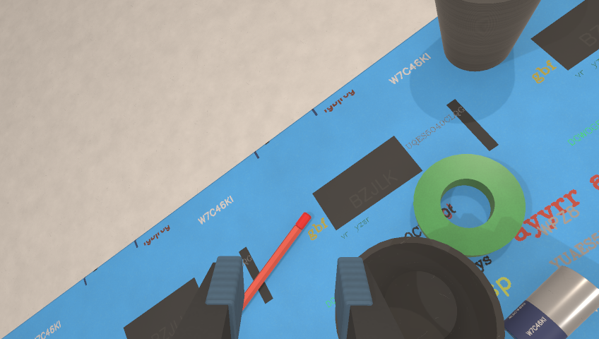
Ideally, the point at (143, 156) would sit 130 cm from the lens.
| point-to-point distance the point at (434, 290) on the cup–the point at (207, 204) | 19 cm |
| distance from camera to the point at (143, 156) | 120 cm |
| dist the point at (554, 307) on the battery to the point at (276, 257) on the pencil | 18 cm |
